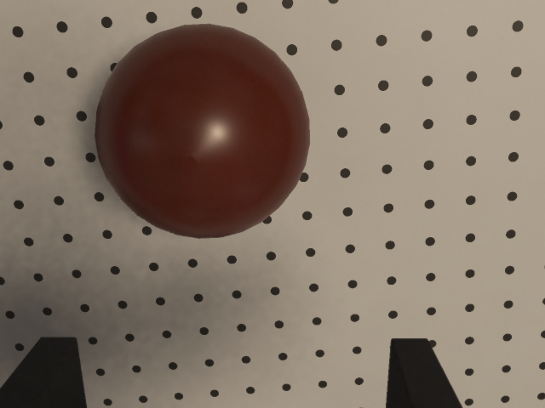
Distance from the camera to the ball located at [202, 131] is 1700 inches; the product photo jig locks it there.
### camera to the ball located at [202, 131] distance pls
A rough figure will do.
1700 inches can't be right. It looks like about 6 inches.

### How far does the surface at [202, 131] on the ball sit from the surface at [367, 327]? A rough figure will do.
5 inches

